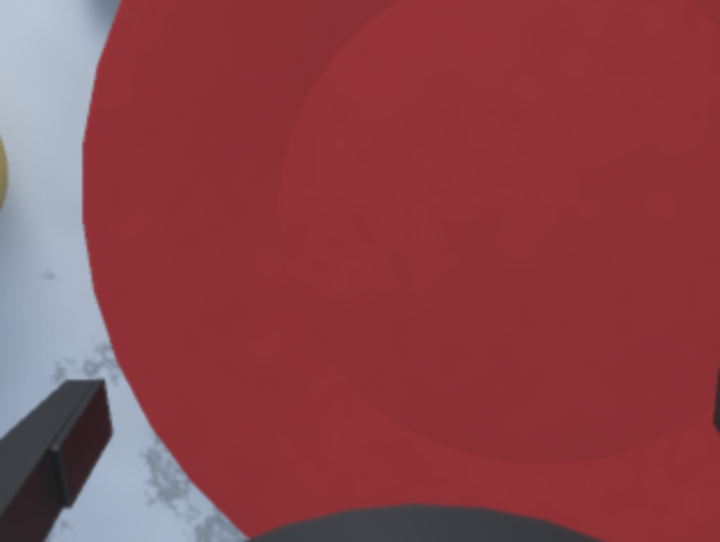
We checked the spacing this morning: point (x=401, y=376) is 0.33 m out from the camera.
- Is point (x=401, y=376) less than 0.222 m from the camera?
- no
